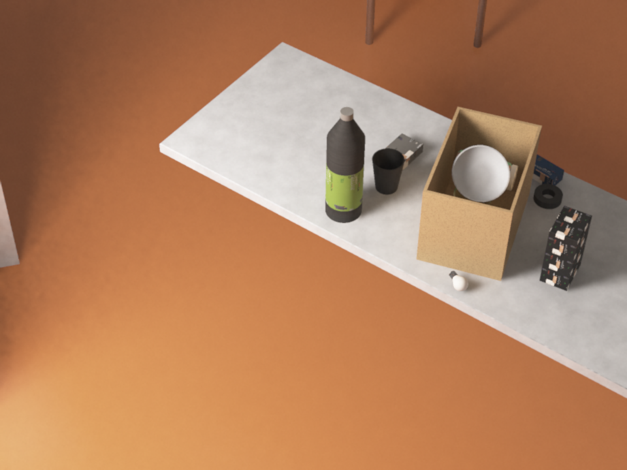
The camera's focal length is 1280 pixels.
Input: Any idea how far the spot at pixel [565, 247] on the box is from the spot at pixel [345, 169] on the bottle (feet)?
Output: 1.7 feet
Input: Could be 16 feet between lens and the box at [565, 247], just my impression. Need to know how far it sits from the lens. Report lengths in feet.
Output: 9.2 feet
